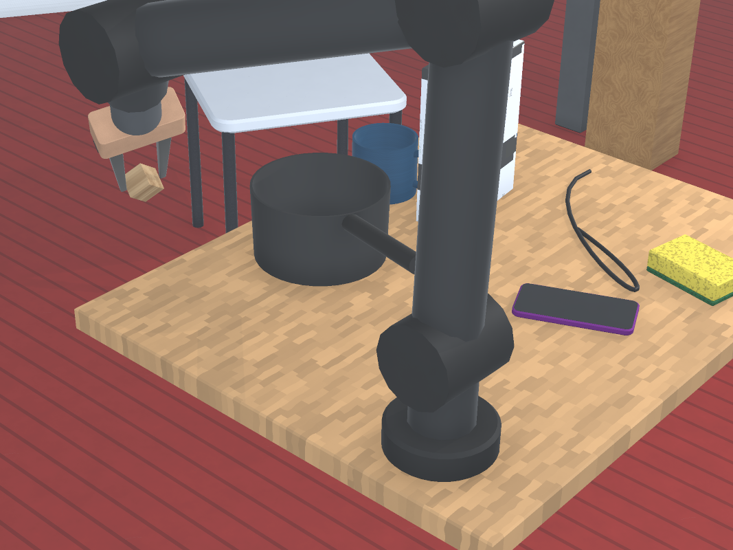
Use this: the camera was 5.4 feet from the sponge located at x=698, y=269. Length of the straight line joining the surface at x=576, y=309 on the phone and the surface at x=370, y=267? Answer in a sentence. As the crow flies, the surface at x=576, y=309 on the phone to the surface at x=370, y=267 is 0.8 feet.
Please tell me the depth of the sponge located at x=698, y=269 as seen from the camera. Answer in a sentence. The distance from the camera to the sponge located at x=698, y=269 is 5.4 feet.
